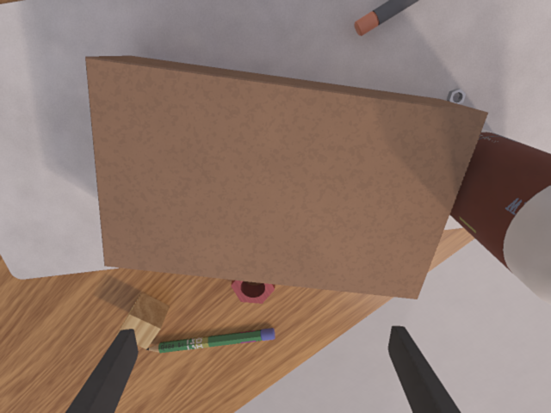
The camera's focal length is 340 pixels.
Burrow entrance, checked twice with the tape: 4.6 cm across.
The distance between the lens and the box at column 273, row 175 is 19.6 cm.
